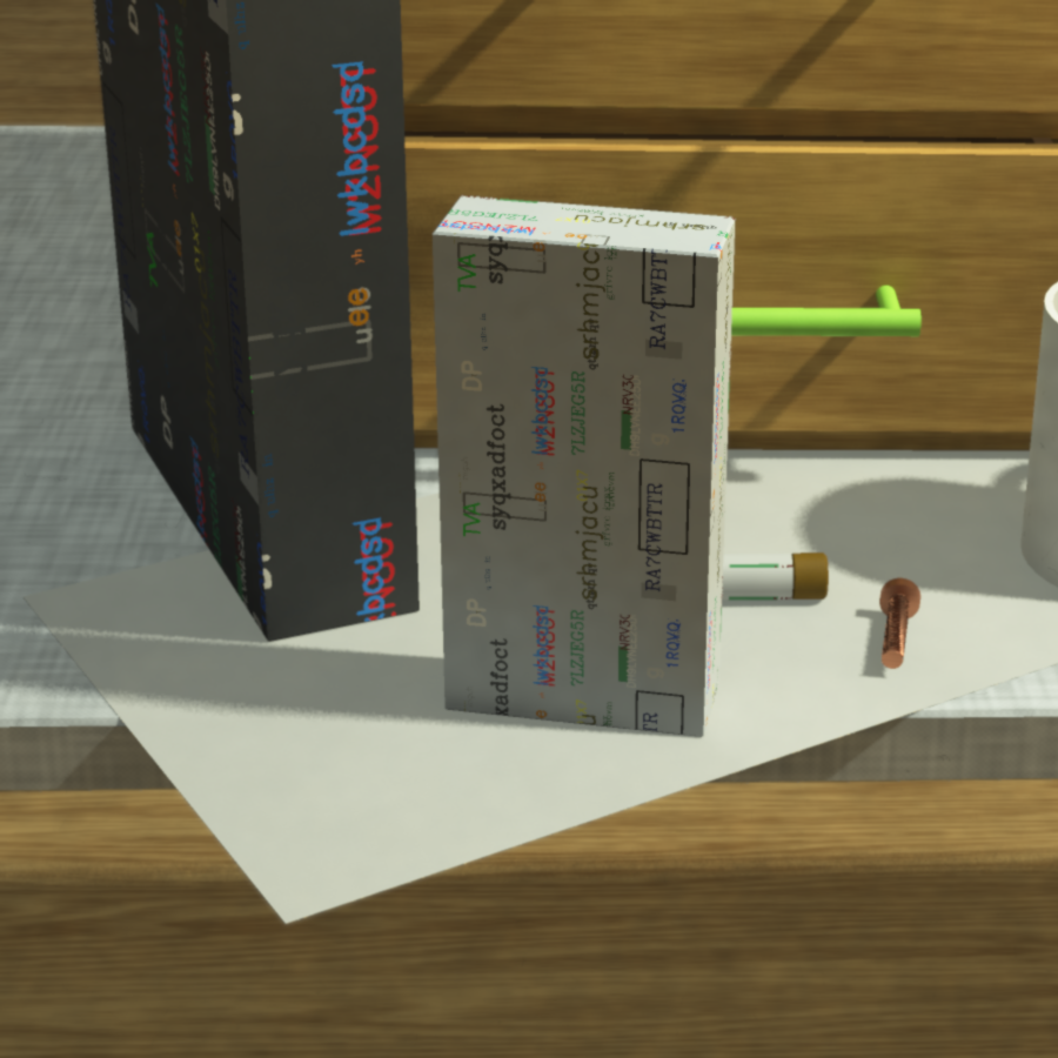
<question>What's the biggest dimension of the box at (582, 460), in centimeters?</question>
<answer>17.8</answer>
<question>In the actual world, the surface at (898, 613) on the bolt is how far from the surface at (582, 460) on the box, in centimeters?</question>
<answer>15.8</answer>
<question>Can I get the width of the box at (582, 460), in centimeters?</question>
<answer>9.4</answer>
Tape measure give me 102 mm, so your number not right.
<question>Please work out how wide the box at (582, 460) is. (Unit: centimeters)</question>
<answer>10.2</answer>
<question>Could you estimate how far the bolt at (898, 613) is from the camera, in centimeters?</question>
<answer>95.4</answer>
